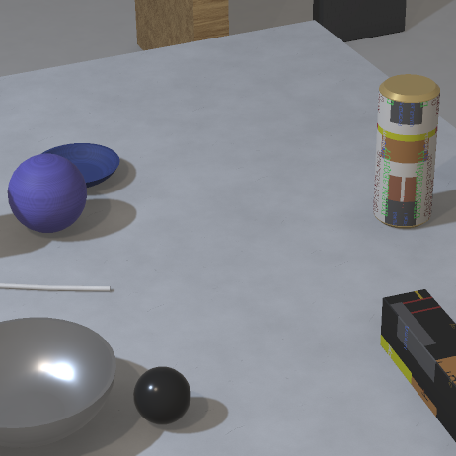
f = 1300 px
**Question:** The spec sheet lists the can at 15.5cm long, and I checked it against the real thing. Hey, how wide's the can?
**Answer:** 5.7cm

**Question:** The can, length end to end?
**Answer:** 15.5cm

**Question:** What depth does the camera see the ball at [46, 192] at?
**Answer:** 129.8cm

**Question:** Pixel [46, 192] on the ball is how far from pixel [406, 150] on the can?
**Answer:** 35.6cm

